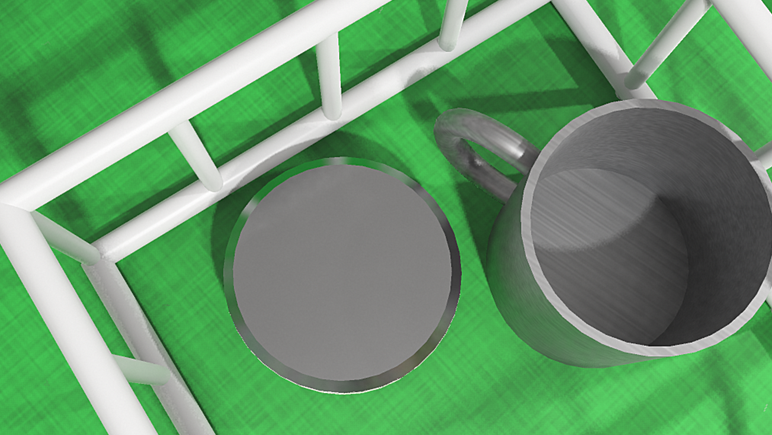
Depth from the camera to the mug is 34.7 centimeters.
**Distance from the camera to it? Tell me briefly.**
The camera is separated from the mug by 34.7 centimeters.

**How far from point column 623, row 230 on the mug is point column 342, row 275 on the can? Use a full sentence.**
The straight-line distance between point column 342, row 275 on the can and point column 623, row 230 on the mug is 11.6 centimeters.

